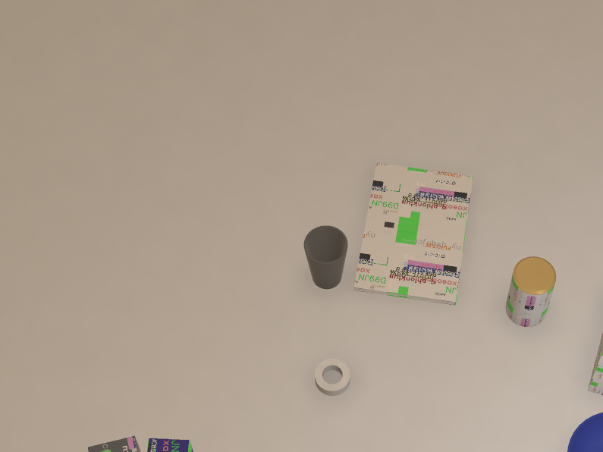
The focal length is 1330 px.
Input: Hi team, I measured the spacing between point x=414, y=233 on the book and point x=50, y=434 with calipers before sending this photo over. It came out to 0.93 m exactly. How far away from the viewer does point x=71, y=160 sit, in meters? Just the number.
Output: 3.21
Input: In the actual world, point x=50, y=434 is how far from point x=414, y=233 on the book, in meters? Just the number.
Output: 0.93
